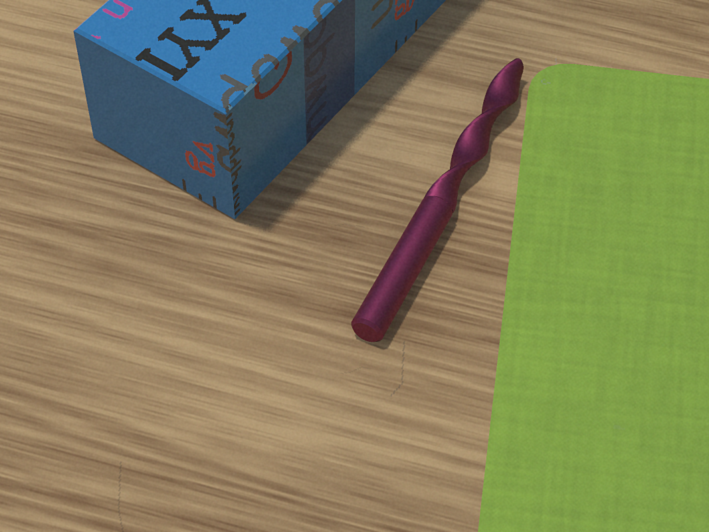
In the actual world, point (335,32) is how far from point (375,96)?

approximately 0.034 m

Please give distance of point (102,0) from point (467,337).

approximately 0.152 m

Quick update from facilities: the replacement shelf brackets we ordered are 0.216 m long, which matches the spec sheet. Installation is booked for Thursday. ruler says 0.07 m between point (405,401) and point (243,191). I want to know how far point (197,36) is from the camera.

approximately 0.386 m

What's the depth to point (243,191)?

approximately 0.4 m

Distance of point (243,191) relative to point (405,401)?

0.07 m

